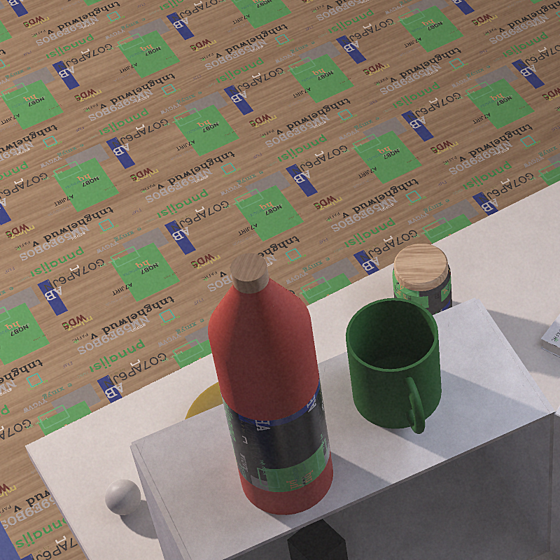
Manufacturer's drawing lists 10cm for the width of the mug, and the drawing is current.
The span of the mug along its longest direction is 15cm.
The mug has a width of 10cm.
